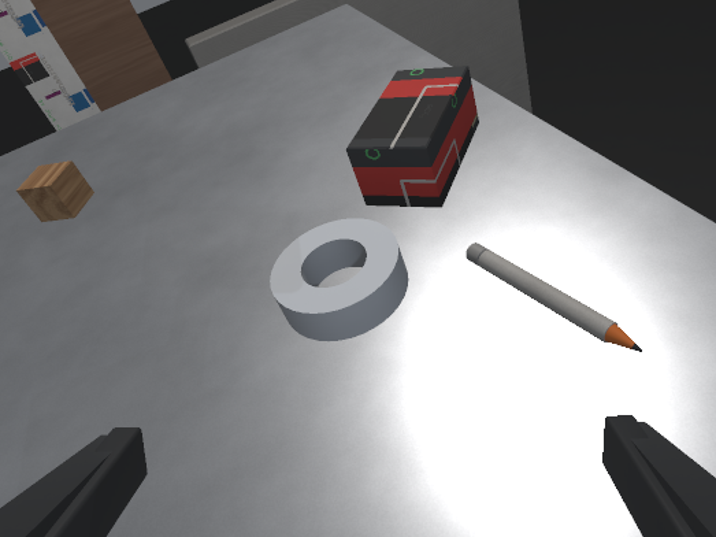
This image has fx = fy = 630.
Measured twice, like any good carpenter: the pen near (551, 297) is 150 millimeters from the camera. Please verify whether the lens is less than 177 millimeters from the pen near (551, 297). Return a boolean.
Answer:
true
